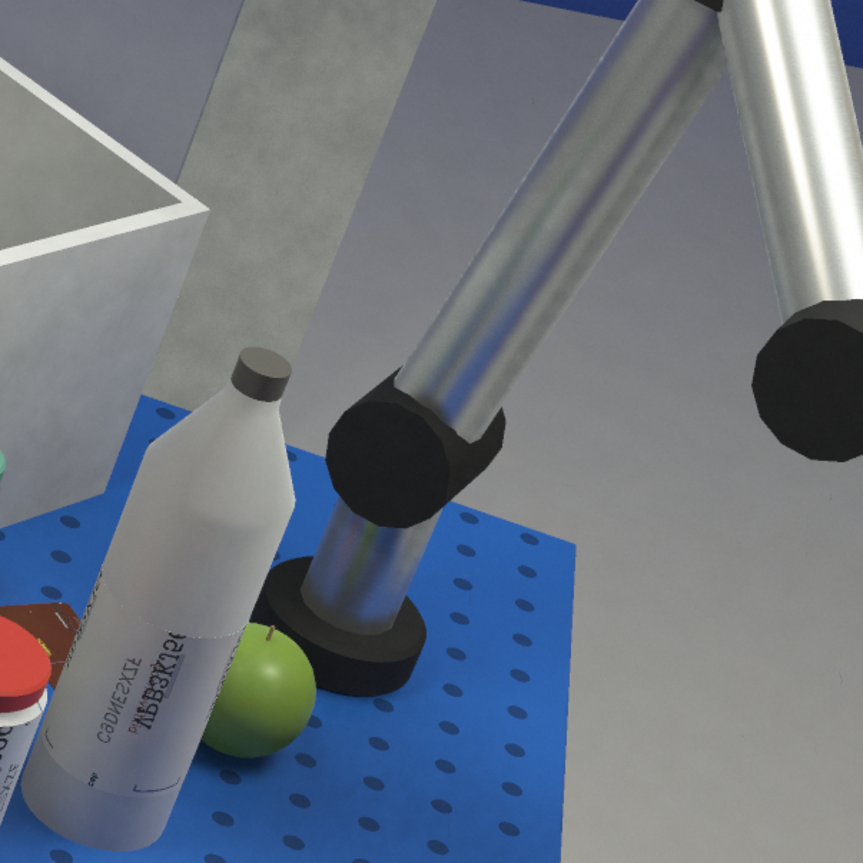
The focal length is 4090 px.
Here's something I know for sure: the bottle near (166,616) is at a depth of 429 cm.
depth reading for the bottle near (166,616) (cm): 429
